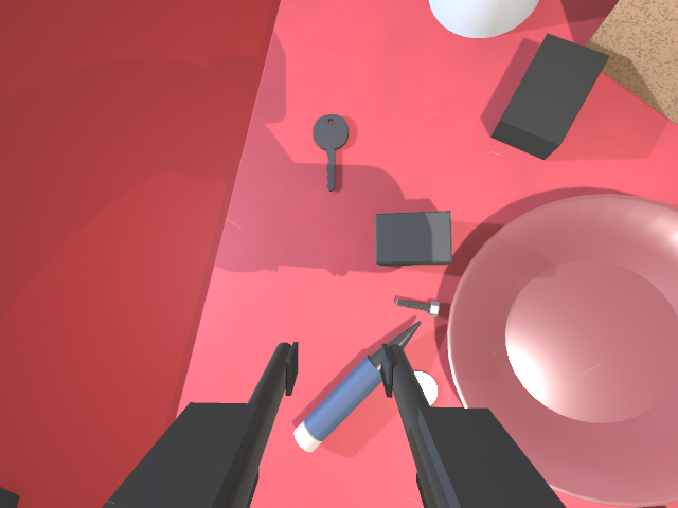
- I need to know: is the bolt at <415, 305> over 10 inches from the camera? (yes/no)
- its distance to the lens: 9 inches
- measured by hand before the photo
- no
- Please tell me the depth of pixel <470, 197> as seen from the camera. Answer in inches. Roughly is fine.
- 9 inches from the camera.
